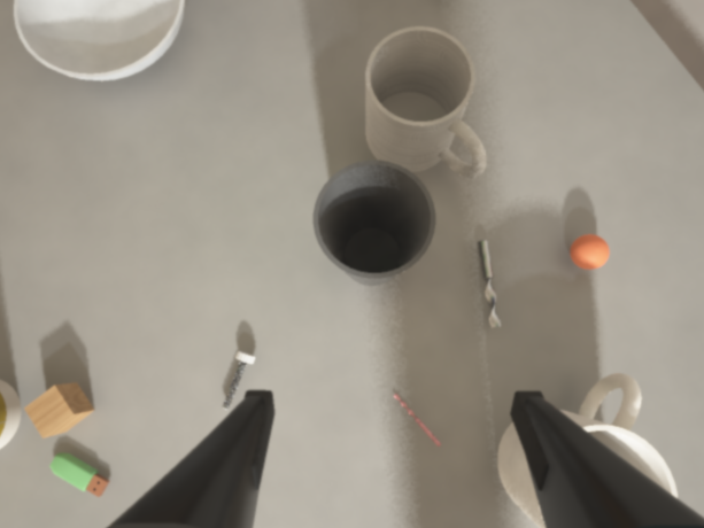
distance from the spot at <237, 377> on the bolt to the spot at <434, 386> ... 0.153 metres
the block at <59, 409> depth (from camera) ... 0.34 metres
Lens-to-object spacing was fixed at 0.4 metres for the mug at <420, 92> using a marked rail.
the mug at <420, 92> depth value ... 0.4 metres
